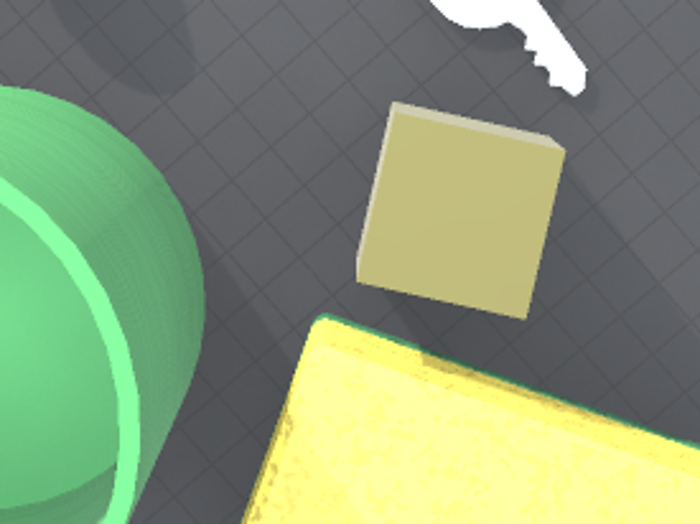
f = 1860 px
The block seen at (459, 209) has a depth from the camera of 34.7 centimetres.
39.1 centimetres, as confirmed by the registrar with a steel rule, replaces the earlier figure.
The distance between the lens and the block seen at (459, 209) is 39.1 centimetres.
